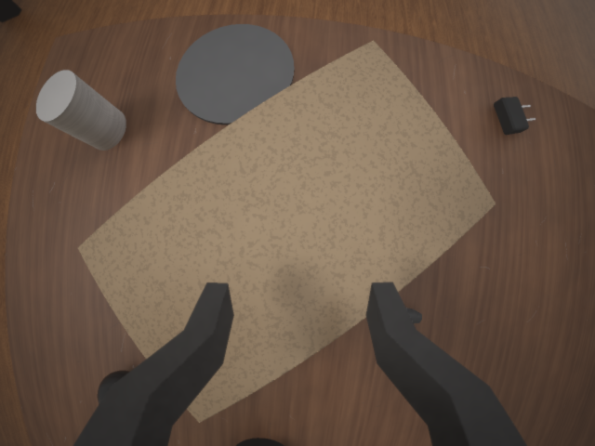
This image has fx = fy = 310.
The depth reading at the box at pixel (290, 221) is 170mm.
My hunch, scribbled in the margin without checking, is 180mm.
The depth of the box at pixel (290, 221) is 170mm.
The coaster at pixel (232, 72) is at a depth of 203mm.
